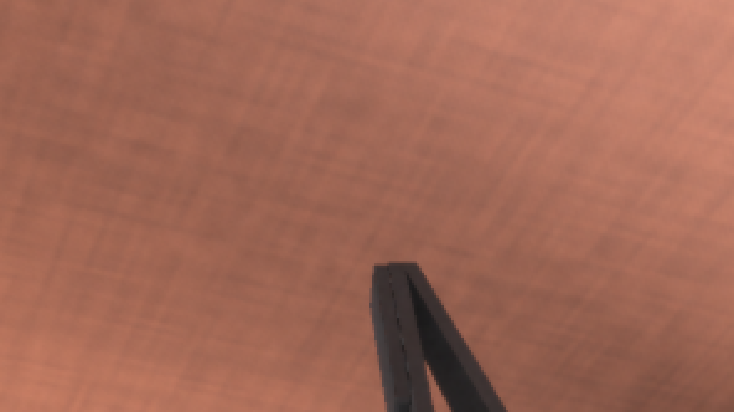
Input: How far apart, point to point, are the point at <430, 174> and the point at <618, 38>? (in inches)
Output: It comes to 2.1 inches.
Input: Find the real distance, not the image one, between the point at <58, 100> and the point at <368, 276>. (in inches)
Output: Around 3.7 inches, point to point.
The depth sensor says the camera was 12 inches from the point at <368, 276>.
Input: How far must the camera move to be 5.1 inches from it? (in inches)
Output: It works out to 6.9 inches.
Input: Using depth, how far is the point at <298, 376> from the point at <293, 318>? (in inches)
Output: I get 1 inch.
